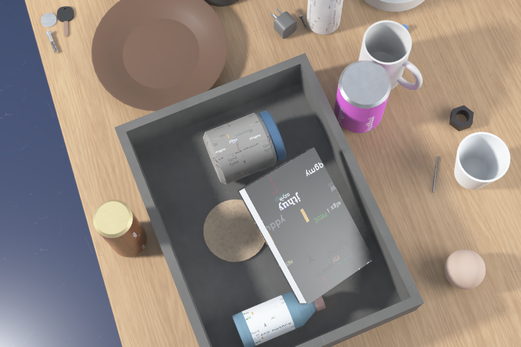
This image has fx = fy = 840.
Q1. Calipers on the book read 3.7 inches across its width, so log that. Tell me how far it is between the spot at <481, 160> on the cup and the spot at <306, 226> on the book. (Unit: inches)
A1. 9 inches.

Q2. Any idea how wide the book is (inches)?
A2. 3.7 inches.

